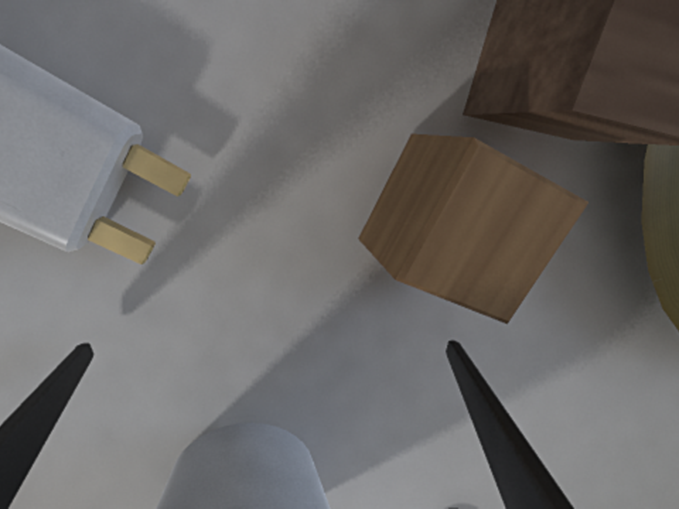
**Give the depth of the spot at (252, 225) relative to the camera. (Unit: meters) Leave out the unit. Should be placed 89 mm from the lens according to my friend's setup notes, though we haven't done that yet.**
0.11

